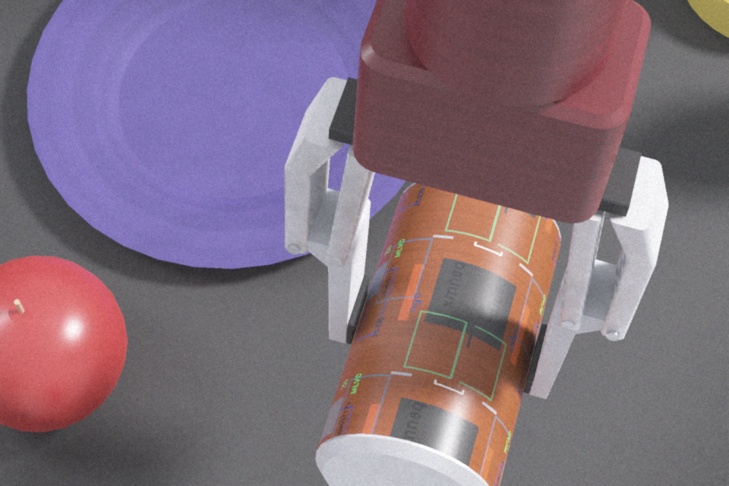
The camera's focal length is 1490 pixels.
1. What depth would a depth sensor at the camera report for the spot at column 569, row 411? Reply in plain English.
Close to 738 millimetres.
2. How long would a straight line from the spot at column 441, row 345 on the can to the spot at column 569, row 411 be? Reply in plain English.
Looks like 232 millimetres.
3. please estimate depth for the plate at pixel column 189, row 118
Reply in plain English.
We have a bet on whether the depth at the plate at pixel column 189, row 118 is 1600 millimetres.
It's 808 millimetres away.
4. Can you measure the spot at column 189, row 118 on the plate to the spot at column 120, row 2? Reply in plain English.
Close to 82 millimetres.
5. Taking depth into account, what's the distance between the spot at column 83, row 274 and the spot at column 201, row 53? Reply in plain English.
Close to 178 millimetres.
